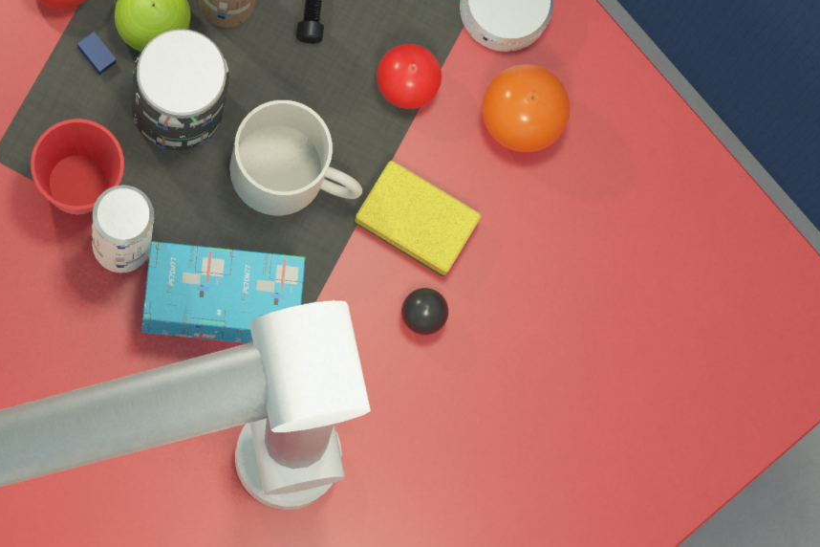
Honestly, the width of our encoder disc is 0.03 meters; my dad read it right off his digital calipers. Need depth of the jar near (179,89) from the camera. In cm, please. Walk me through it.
Physical size ~ 8.4 cm
Opposite edges: (132, 86), (226, 92)
Size in pixels = sqrt((226 - 132)**2 + (92 - 86)**2) = 94 px
Focal length ~ 2730 px
Depth = focal length * physical size / size in pixels = 2730 * 8.4 / 94 = 244.0 cm
